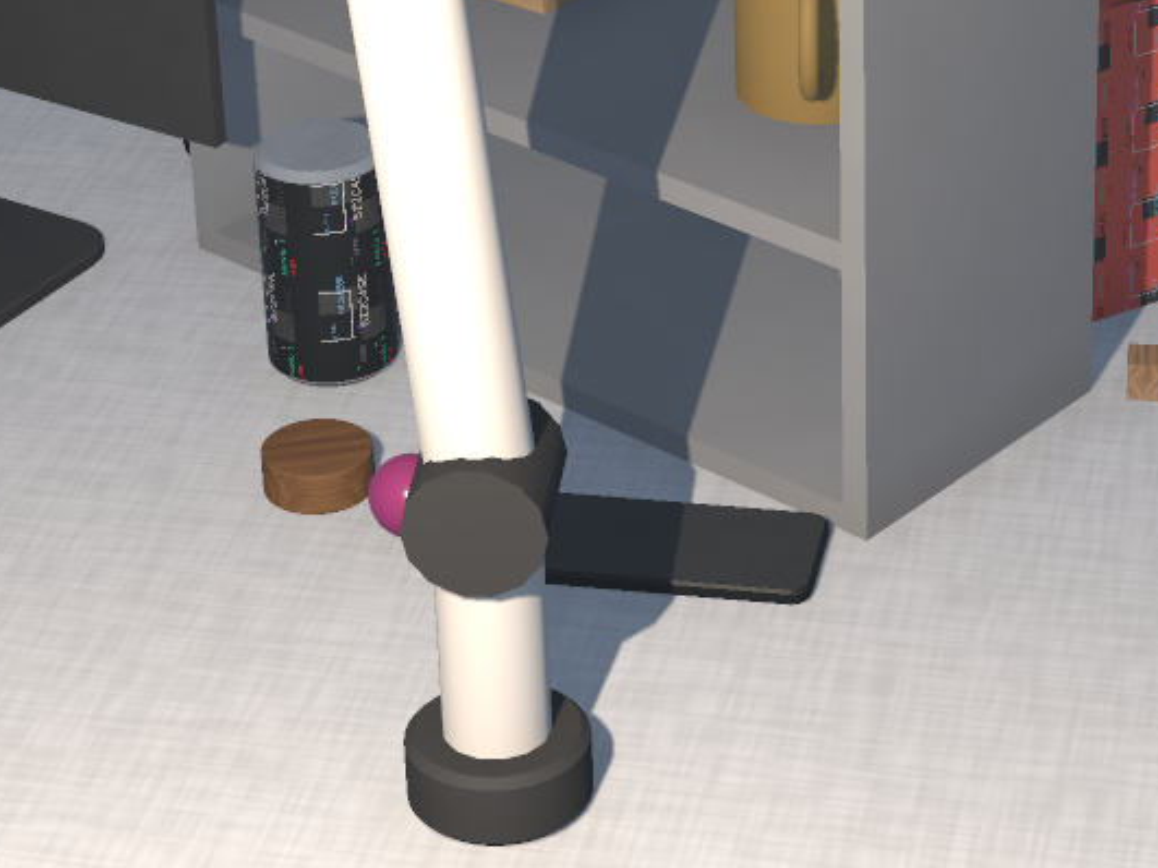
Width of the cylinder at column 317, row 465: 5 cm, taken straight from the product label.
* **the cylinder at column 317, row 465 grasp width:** 5 cm
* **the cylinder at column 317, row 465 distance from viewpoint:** 186 cm
